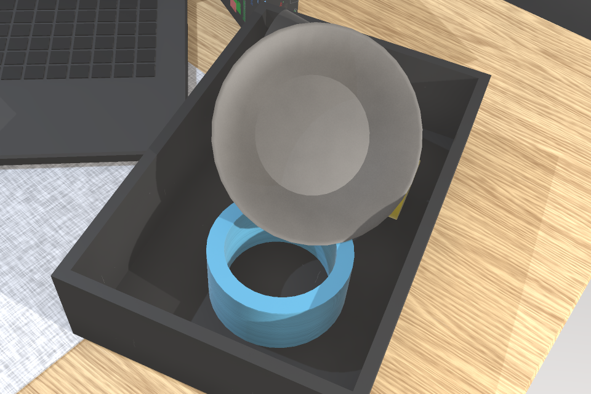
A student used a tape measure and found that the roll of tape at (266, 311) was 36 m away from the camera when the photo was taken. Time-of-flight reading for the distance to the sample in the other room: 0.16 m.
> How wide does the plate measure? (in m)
roughly 0.147 m
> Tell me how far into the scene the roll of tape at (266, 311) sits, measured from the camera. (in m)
Roughly 0.453 m. The 36 m figure must have the wrong number or unit.
